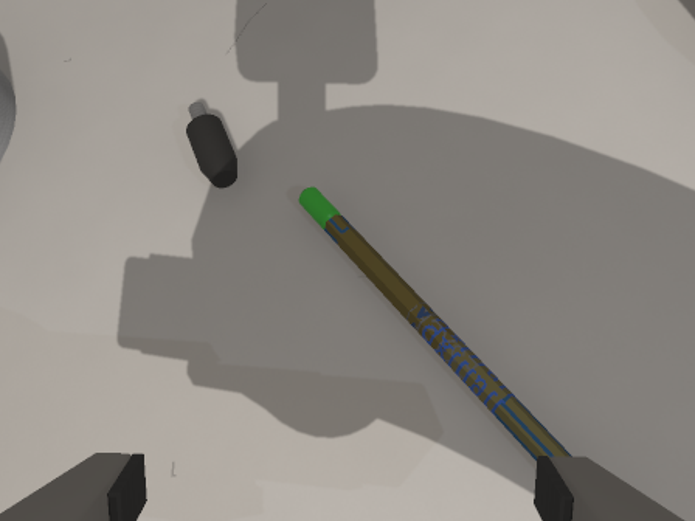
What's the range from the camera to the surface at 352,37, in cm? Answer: 23.3 cm.
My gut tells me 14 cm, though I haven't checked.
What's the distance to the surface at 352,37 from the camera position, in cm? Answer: 23.3 cm.
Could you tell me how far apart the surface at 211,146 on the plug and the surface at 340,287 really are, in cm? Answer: 6.3 cm.
